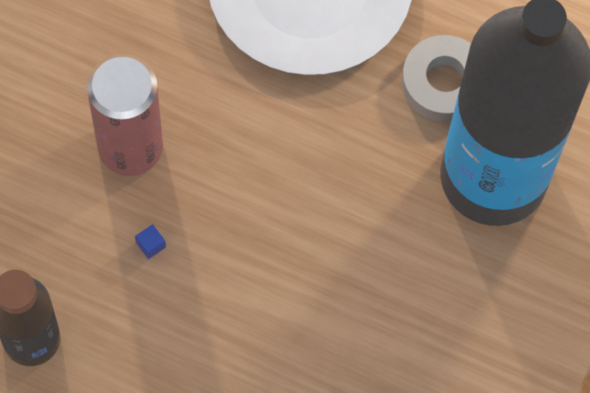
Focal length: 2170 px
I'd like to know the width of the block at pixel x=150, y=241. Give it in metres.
Approximately 0.02 m.

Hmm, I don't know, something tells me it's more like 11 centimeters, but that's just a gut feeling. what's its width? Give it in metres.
I'd estimate 0.02 m.

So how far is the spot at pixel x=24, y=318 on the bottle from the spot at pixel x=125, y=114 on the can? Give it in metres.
About 0.17 m.

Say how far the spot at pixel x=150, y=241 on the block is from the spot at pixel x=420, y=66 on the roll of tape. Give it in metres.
They're about 0.26 m apart.

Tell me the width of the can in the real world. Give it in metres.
It measures about 0.05 m.

